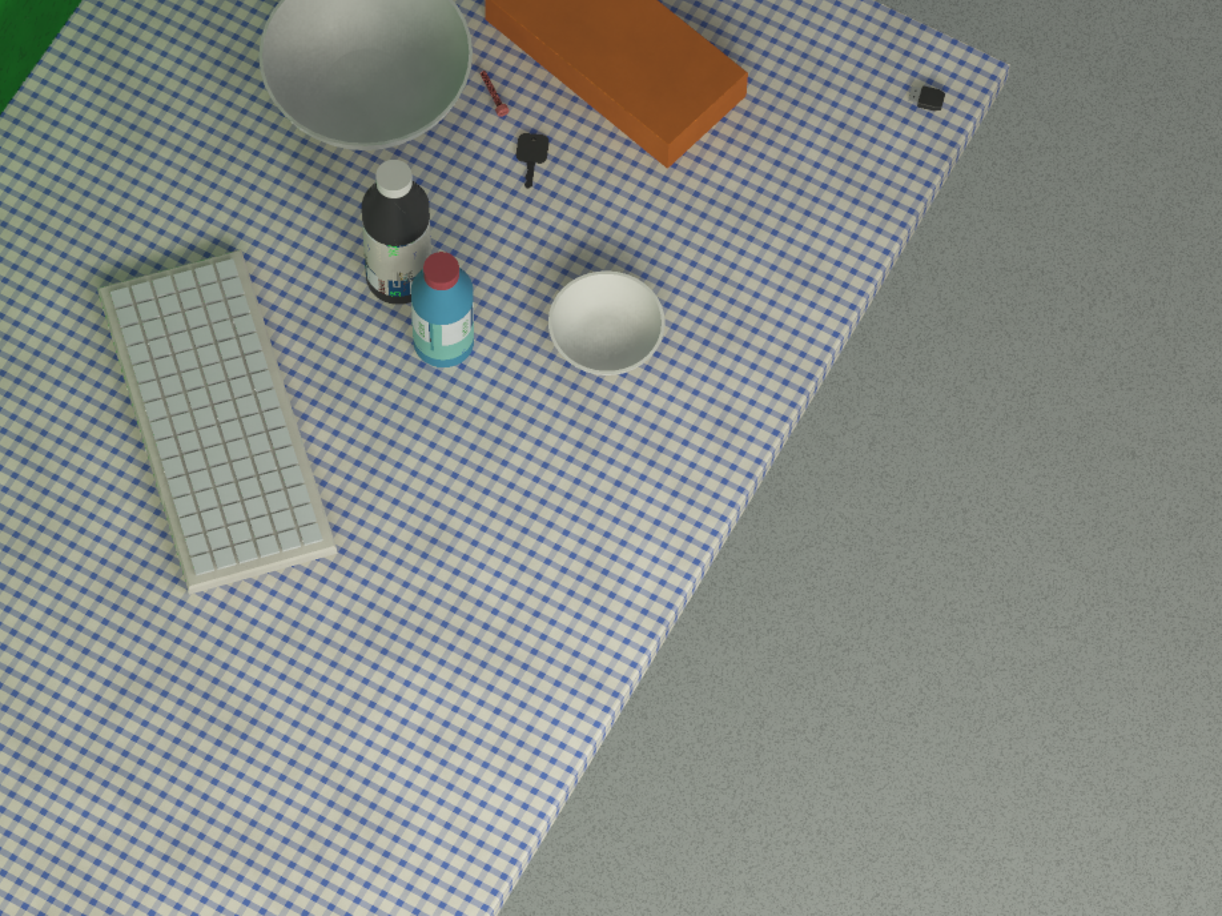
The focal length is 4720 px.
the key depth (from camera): 416 cm
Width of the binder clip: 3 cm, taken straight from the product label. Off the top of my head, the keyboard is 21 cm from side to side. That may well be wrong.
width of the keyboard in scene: 13 cm
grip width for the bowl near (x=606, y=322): 10 cm
